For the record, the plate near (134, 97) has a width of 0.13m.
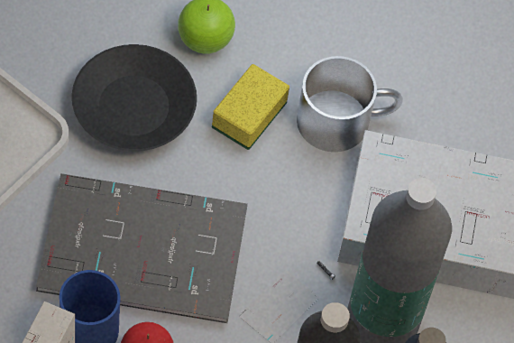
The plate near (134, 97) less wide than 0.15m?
yes

